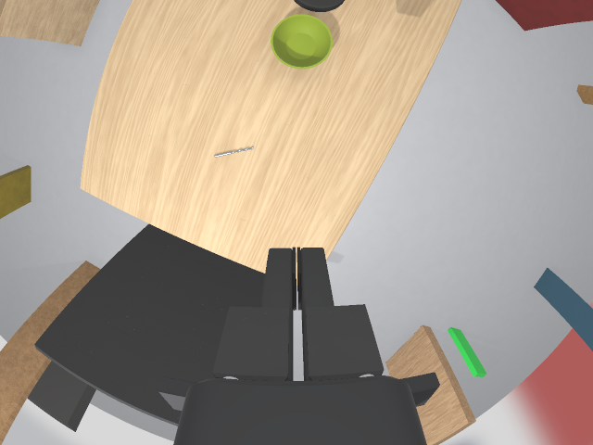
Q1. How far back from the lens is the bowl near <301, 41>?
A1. Measured from the camera, the bowl near <301, 41> is 32 centimetres away.

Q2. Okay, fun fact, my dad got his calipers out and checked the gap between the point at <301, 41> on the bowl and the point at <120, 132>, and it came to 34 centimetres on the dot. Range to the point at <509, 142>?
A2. The distance from the camera to the point at <509, 142> is 103 centimetres.

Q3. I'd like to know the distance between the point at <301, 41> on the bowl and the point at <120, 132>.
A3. From the point at <301, 41> on the bowl to the point at <120, 132> it is 34 centimetres.

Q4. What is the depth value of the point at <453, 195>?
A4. Seen from the camera, the point at <453, 195> lies at a depth of 115 centimetres.

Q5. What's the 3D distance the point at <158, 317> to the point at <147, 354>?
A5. The distance from the point at <158, 317> to the point at <147, 354> is 13 centimetres.

